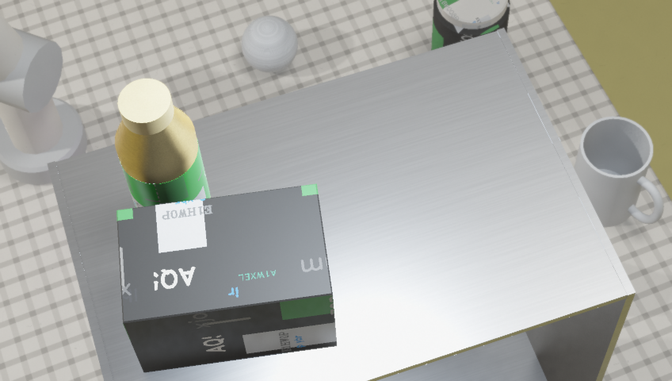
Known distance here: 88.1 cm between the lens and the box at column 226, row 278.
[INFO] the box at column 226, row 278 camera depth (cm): 88.1
